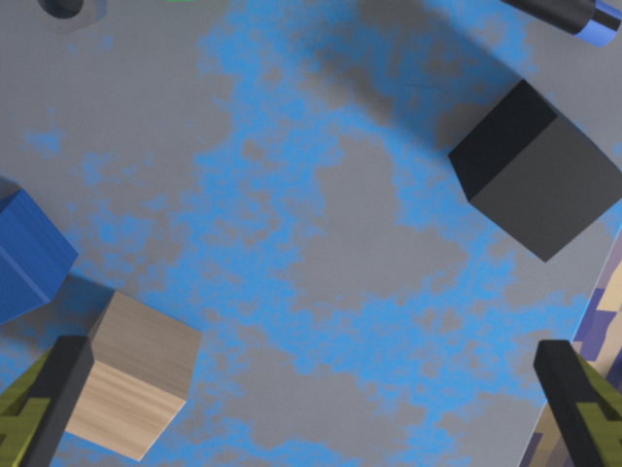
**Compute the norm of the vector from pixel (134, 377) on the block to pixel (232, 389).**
approximately 78mm

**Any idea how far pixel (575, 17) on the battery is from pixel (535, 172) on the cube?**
approximately 57mm

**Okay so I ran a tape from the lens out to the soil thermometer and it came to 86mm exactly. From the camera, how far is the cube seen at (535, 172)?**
approximately 226mm

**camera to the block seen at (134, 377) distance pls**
approximately 273mm

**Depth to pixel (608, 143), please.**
approximately 265mm

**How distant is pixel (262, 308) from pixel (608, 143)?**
approximately 173mm

